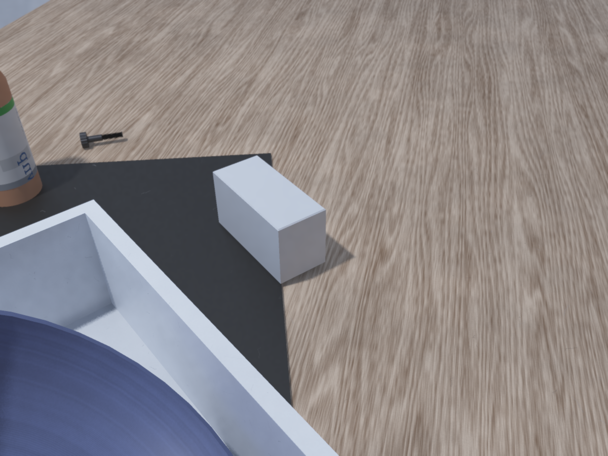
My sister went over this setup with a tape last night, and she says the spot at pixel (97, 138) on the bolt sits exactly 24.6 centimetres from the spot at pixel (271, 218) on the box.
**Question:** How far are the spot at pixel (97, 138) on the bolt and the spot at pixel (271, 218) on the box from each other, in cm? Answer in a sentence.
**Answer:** The stated value is 24.6 centimetres.

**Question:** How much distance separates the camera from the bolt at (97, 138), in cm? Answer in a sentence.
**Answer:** The depth is 54.1 centimetres.

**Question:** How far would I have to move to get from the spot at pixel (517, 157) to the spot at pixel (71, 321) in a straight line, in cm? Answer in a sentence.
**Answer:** I get 38.6 centimetres.

